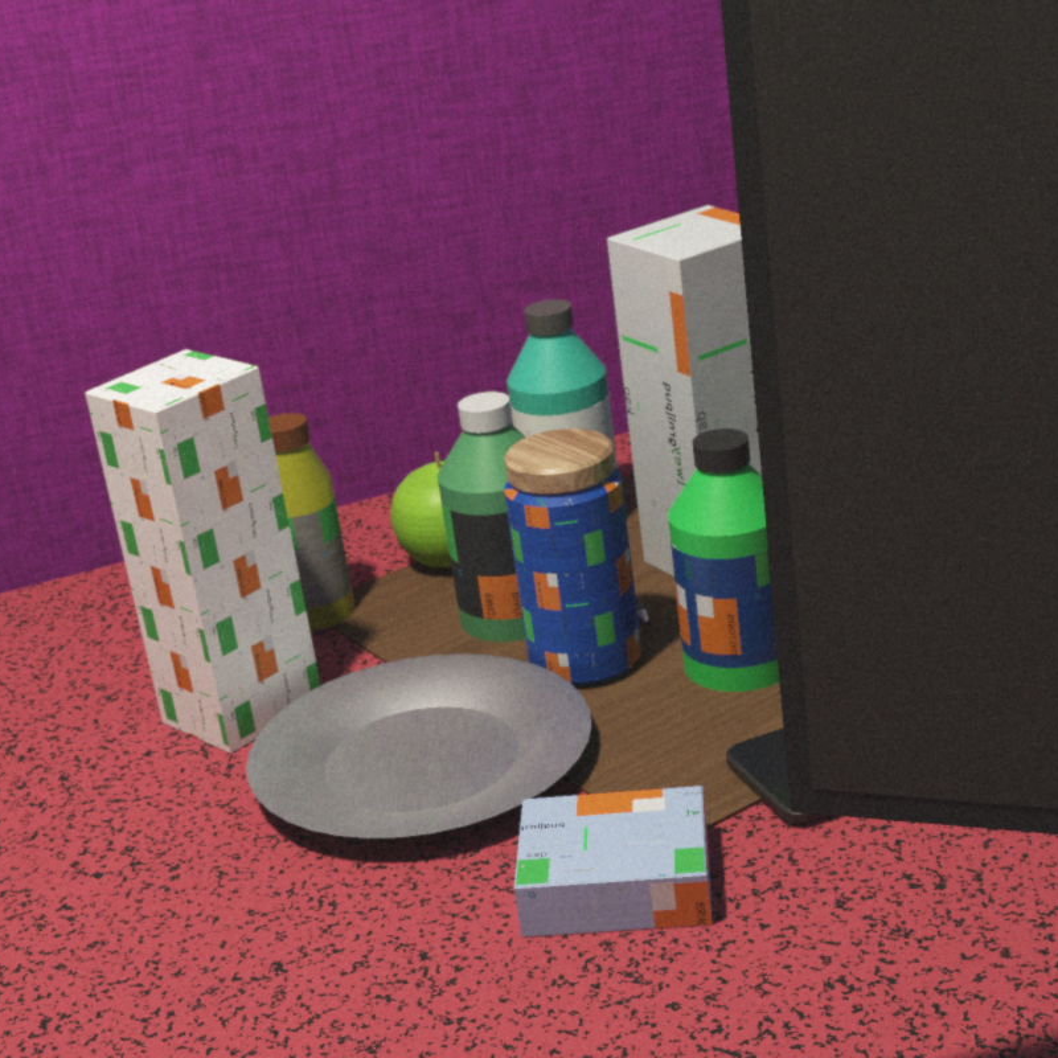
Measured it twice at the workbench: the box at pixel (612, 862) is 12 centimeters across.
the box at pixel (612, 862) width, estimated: 12 centimeters
